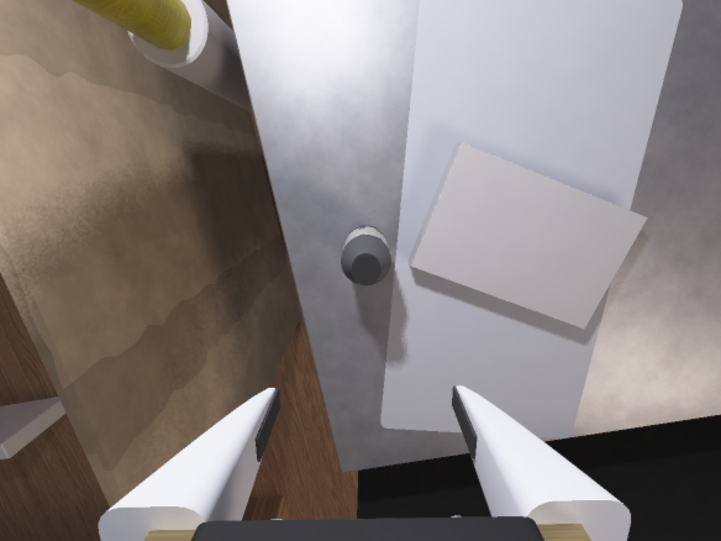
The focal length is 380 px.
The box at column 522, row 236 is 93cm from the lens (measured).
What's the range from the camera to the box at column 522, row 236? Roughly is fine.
93cm from the camera.
